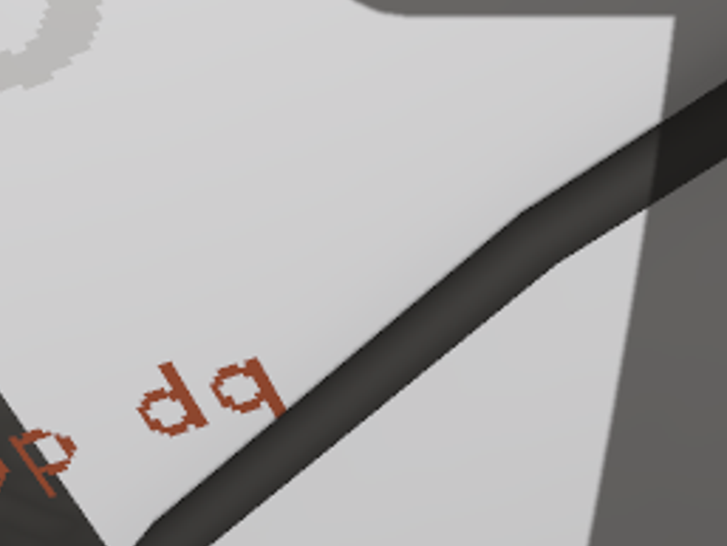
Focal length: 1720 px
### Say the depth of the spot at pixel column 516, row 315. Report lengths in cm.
13.7 cm

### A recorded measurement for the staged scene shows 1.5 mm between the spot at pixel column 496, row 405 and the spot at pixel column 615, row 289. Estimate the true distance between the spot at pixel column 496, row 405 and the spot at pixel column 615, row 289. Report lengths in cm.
That 1.5 mm doesn't fit this picture. I'd estimate 1.5 cm.

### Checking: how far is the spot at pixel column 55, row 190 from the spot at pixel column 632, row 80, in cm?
4.2 cm

